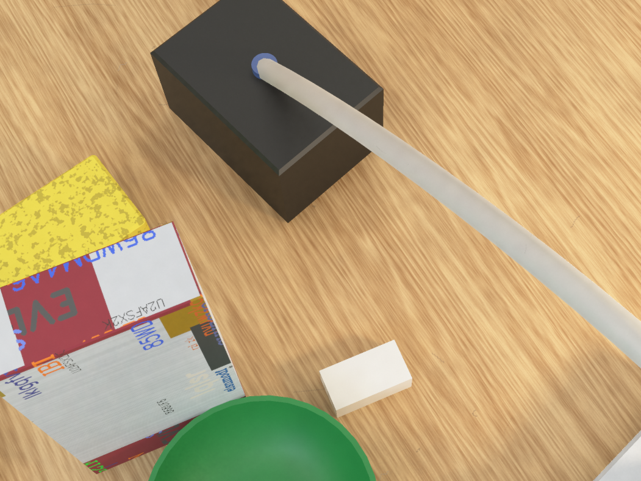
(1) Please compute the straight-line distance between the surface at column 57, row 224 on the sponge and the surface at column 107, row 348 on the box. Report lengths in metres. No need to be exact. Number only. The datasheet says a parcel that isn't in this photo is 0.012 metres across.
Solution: 0.19
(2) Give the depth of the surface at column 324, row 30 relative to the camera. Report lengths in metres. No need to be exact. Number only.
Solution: 0.69
